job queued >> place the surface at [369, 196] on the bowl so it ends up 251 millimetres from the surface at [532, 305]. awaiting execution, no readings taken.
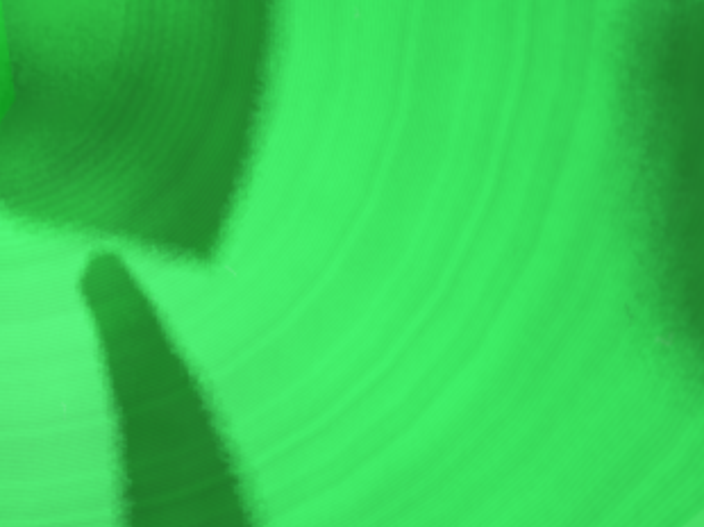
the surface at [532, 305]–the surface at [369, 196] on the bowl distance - 27 millimetres.
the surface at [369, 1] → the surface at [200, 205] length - 45 millimetres.
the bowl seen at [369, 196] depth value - 87 millimetres.
